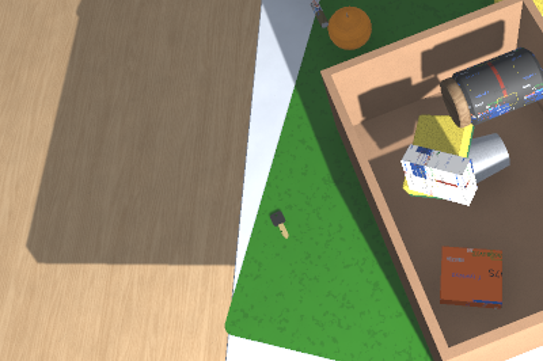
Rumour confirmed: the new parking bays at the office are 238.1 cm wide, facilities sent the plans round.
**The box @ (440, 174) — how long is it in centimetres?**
about 9.4 cm

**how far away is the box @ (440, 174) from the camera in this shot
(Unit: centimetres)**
about 96 cm

